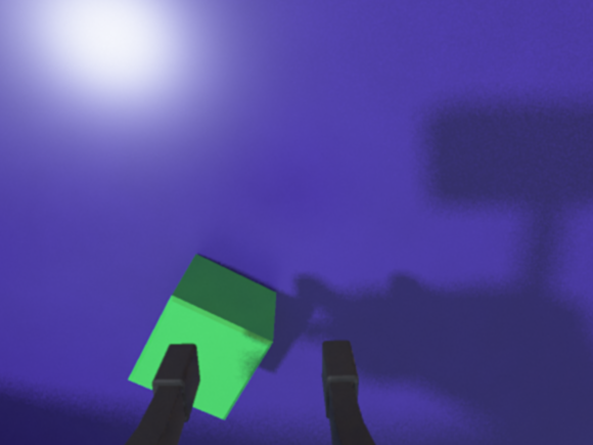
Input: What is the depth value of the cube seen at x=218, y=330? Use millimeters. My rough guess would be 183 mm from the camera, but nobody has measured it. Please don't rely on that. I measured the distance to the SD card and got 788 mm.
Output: approximately 160 mm
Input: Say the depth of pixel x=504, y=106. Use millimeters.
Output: approximately 177 mm
